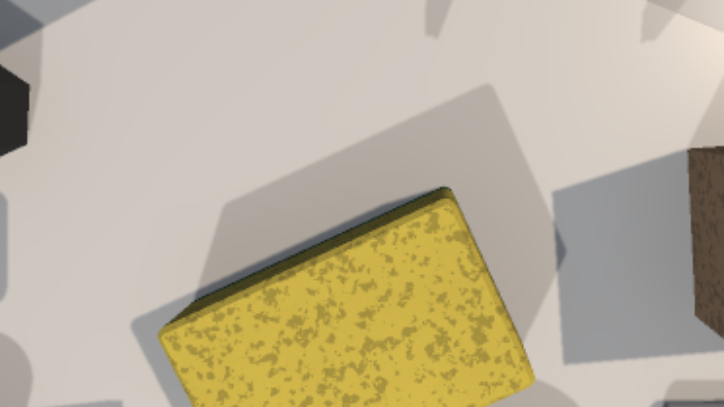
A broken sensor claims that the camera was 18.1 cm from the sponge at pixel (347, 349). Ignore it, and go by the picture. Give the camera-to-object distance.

25.3 cm

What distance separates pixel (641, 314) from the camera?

28 cm

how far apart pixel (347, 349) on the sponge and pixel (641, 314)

11.6 cm

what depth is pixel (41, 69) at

28.8 cm

